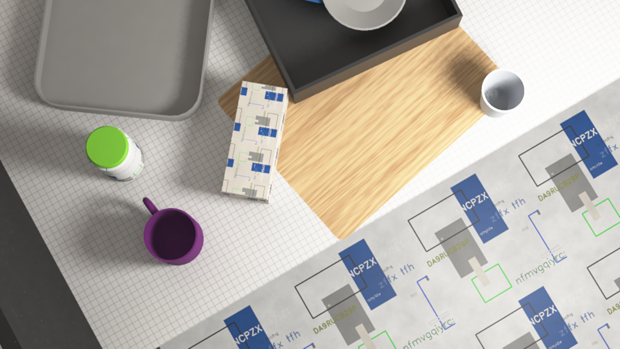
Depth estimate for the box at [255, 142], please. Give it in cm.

About 182 cm

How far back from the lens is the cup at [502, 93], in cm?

About 191 cm

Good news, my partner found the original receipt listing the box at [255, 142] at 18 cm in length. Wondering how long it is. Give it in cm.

18 cm

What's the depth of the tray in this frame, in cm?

About 187 cm

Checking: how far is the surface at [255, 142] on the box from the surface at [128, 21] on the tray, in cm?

About 30 cm

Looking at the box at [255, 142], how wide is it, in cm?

About 7 cm

